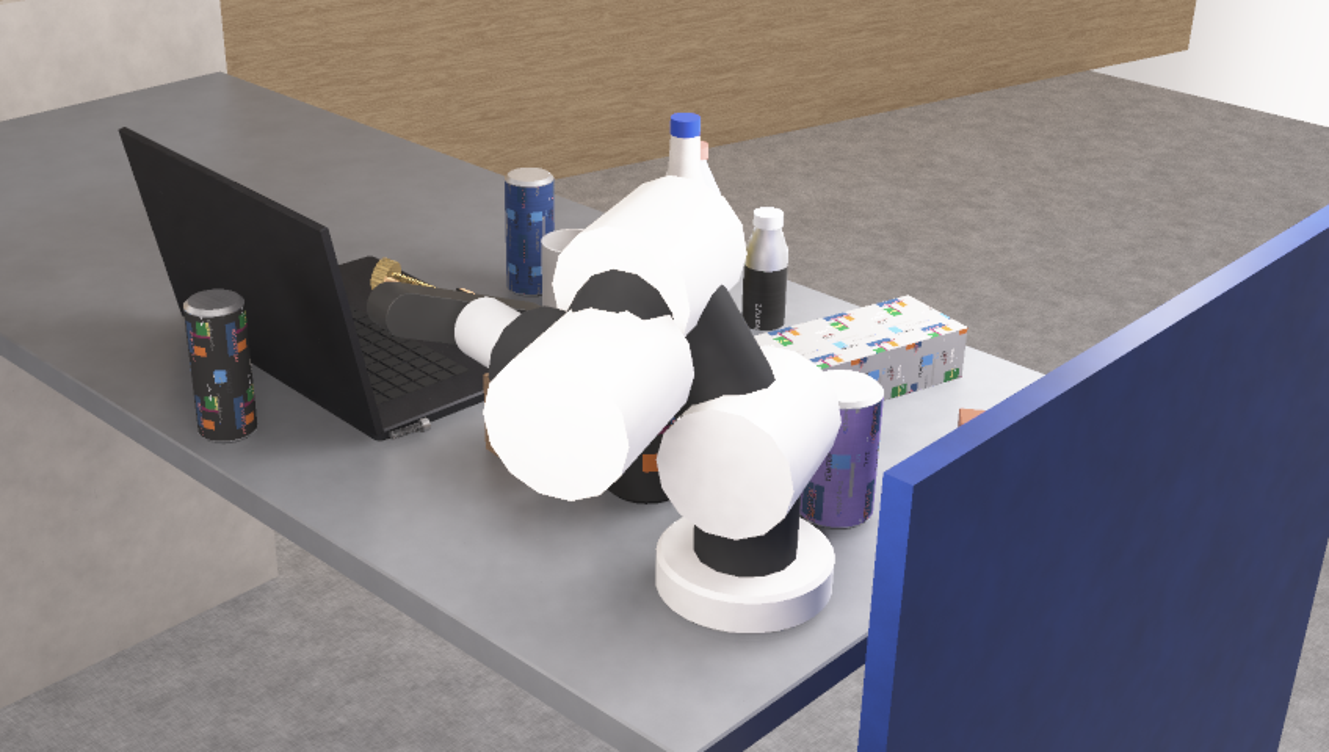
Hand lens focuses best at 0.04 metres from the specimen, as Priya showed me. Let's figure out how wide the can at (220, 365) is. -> 0.05 metres
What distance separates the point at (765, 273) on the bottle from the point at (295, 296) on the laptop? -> 0.48 metres
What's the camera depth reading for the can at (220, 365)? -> 1.46 metres
